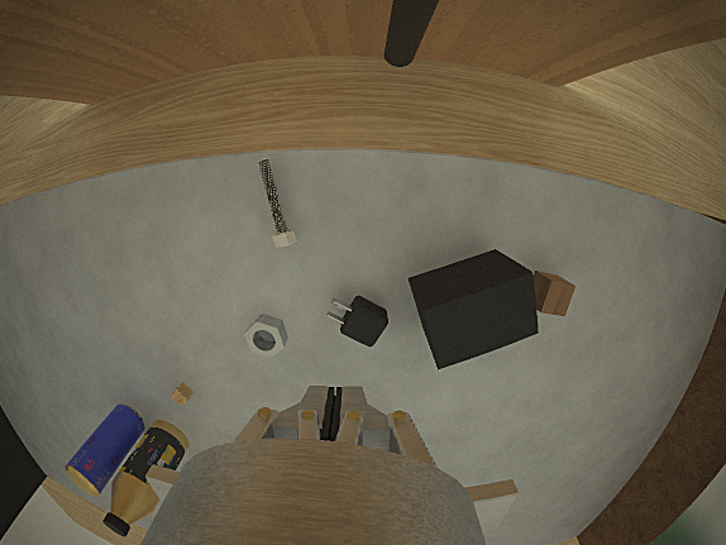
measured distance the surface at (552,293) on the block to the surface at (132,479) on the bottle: 45.5 centimeters
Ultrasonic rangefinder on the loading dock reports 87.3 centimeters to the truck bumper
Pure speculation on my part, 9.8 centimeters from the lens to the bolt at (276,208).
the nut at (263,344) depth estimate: 26.2 centimeters
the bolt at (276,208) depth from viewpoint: 22.5 centimeters
